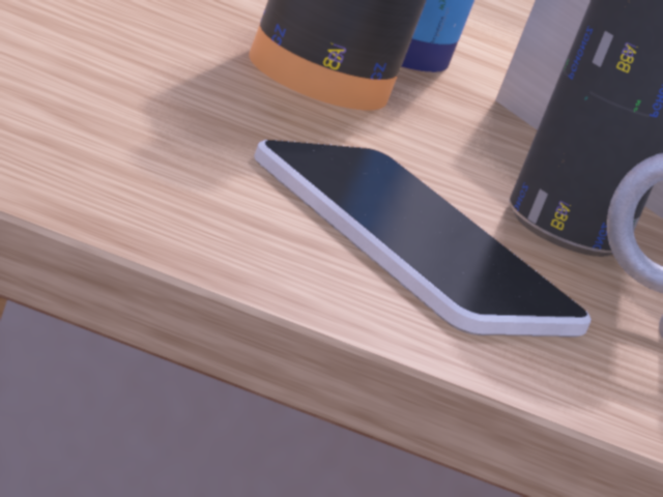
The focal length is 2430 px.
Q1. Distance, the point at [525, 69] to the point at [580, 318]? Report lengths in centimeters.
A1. 26.8 cm

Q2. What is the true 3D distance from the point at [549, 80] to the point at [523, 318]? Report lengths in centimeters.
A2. 27.4 cm

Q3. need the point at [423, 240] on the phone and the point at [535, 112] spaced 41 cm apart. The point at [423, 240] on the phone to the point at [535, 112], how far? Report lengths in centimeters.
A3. 23.8 cm

